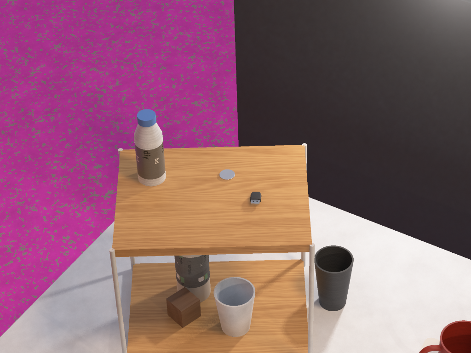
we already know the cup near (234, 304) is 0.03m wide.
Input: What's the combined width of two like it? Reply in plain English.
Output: Going by the figure you gave, it's 0.06m.
